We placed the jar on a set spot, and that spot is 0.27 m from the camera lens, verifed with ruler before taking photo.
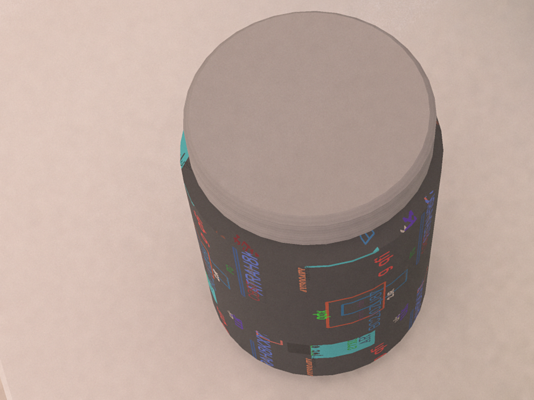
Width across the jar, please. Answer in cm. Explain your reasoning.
Distance = 27.0 cm, as given
Edge pixels: (192, 217), (441, 167)
Apparent size = √((441 - 192)² + (217 - 167)²) = 254 px
Focal length ≈ 1230 px
Physical size = distance · apparent size / focal length = 27.0 · 254 / 1230 = 5.6 cm
